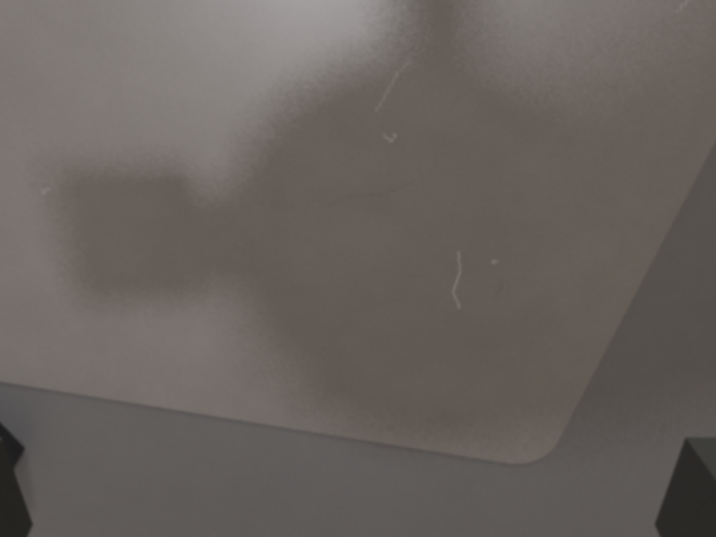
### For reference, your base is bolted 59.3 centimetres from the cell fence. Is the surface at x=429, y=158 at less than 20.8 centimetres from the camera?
Yes

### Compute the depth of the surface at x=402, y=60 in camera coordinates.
Around 16.6 centimetres

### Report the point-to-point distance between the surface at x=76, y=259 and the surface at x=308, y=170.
Around 7.6 centimetres

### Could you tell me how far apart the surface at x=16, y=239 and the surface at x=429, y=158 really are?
Around 12.3 centimetres

